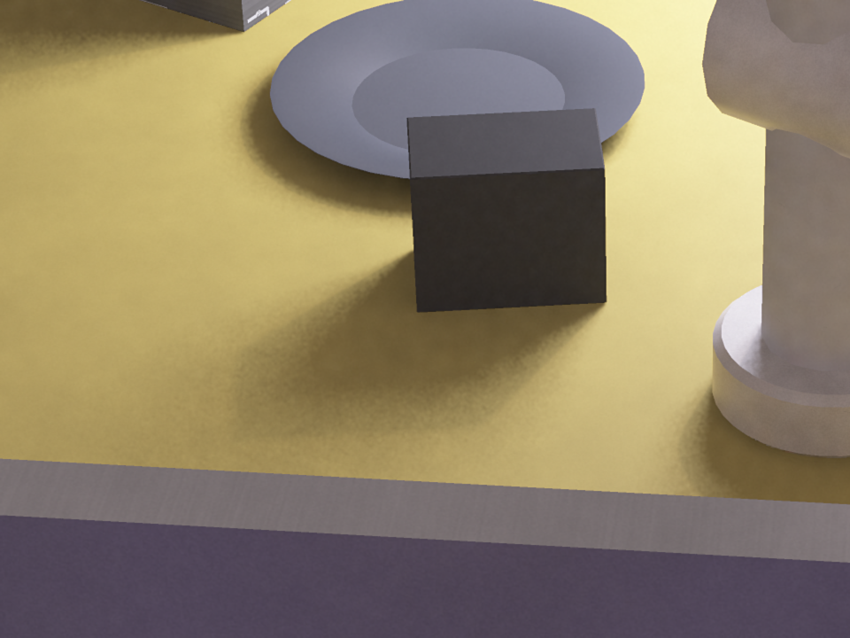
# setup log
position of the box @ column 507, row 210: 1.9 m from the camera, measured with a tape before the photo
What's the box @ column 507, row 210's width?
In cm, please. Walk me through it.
Depth ≈ 190.0 cm (from the question)
Edge pixels: (412, 215), (605, 204)
Size in pixels = √((605 − 412)² + (215 − 204)²) = 193 px
Focal length ≈ 3080 px
Real size = depth × size in pixels ÷ focal length = 190.0 × 193 ÷ 3080 = 11.9 cm
